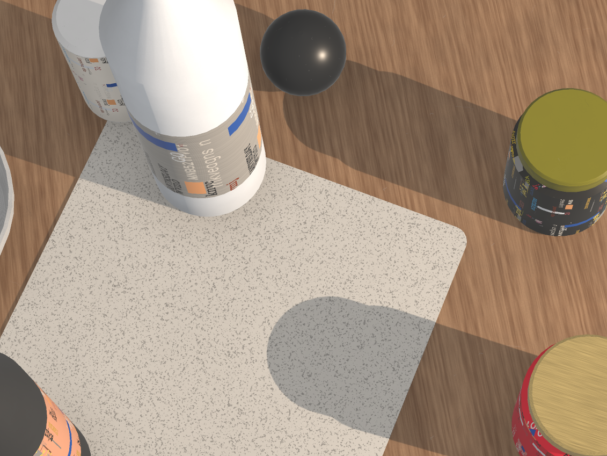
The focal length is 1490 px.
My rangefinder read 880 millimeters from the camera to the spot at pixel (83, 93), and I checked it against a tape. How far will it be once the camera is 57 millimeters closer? 823 millimeters.
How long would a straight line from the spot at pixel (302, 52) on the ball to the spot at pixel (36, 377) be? 240 millimeters.
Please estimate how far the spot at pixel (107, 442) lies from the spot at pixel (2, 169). 167 millimeters.
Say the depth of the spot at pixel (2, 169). 858 millimeters.
